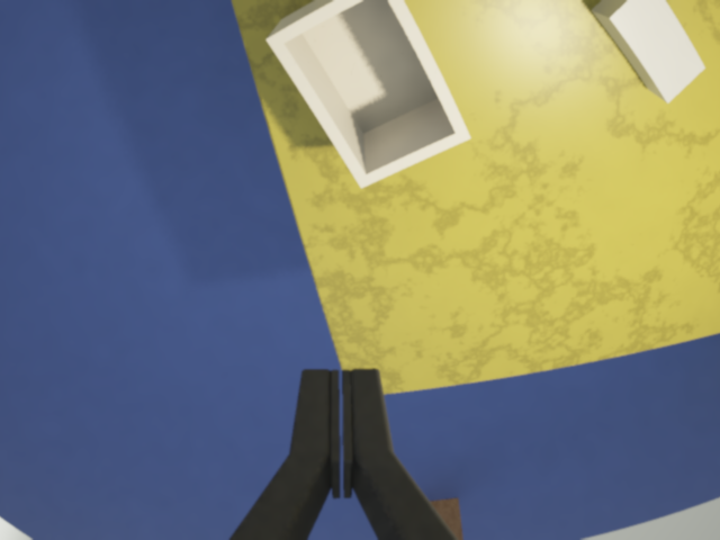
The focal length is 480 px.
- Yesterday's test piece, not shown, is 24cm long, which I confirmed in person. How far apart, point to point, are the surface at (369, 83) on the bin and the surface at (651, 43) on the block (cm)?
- about 22cm
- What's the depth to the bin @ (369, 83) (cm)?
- about 34cm
